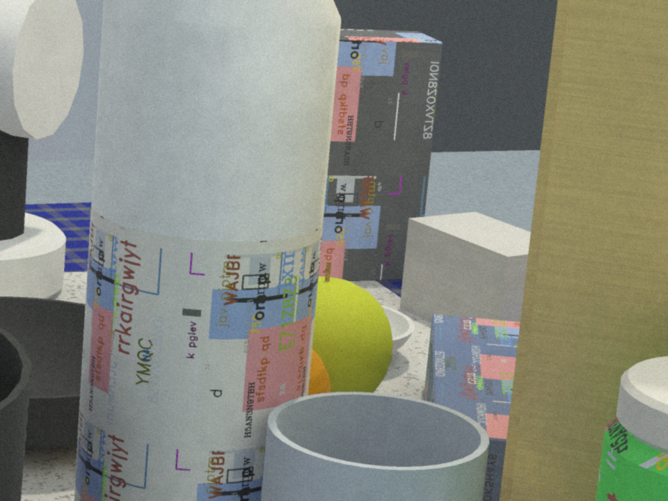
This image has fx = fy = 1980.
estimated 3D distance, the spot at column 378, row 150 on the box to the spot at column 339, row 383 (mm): 288
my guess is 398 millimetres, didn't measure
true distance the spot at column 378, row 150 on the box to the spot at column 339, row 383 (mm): 288
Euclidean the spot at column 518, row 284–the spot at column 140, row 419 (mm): 440
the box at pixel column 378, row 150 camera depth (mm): 1238
